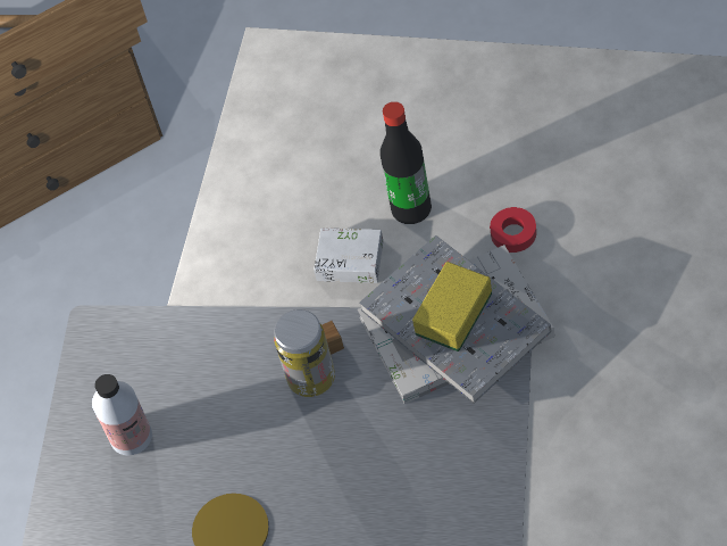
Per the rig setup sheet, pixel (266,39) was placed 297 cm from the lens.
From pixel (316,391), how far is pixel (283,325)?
12 cm
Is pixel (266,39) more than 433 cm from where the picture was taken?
No
